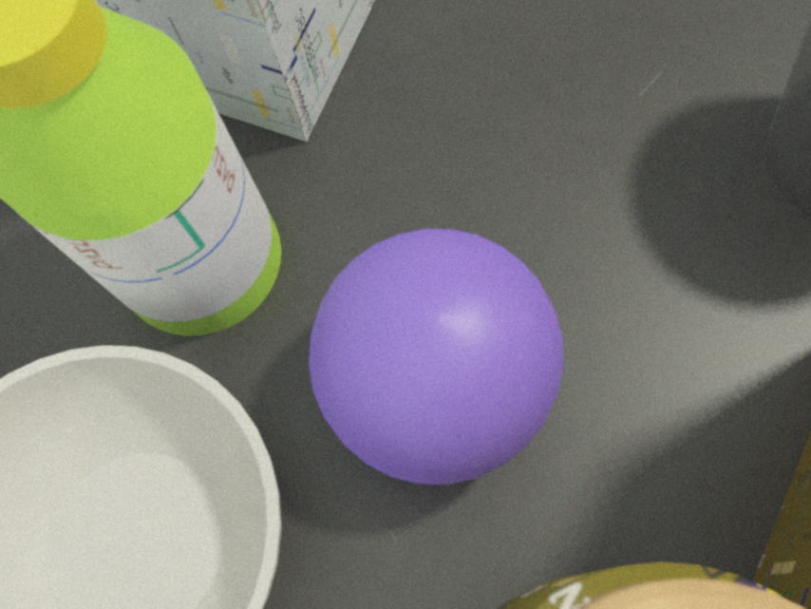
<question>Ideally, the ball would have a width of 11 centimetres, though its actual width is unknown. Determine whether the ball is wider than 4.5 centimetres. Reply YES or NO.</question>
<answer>YES.</answer>
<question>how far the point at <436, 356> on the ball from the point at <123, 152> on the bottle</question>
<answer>Estimated: 8 centimetres.</answer>
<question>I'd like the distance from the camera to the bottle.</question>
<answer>Approximately 17.6 centimetres.</answer>
